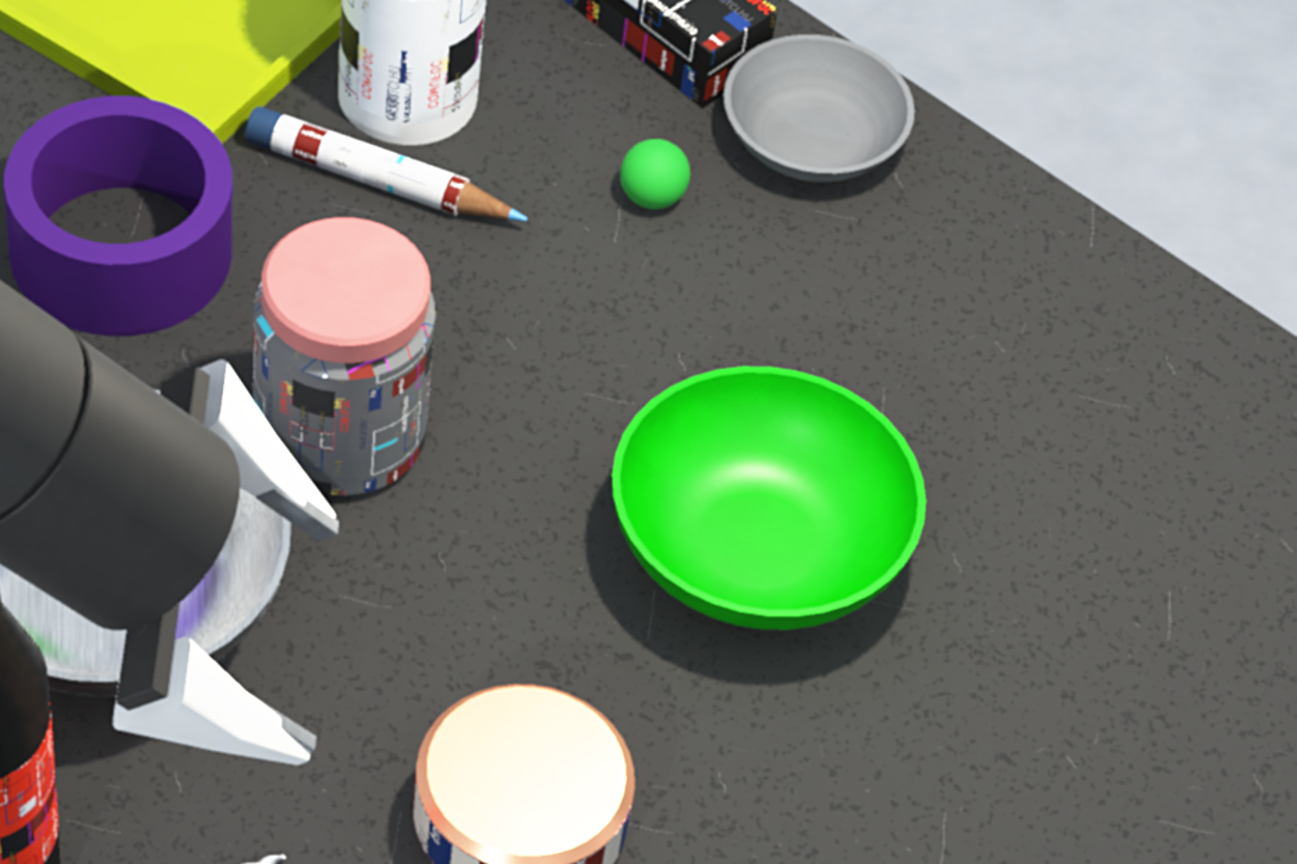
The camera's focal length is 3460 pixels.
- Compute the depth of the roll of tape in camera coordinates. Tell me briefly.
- About 1.55m.
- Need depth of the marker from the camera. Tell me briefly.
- 1.56m.
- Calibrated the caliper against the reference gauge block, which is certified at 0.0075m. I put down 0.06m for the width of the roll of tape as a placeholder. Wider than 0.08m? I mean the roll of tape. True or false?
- true
